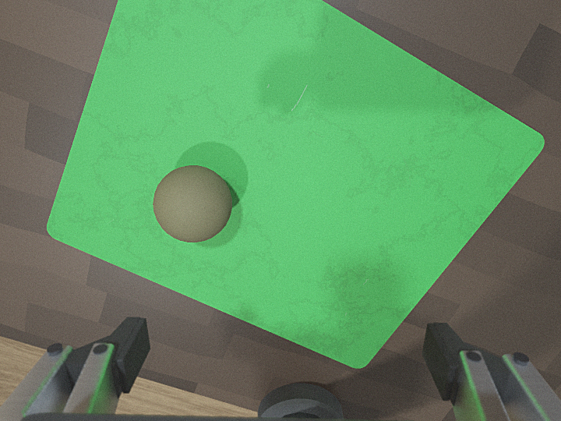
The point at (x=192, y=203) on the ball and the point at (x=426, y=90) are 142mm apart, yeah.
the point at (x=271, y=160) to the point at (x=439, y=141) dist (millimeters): 99
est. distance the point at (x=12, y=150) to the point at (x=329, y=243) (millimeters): 204
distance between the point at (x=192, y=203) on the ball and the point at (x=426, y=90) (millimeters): 142
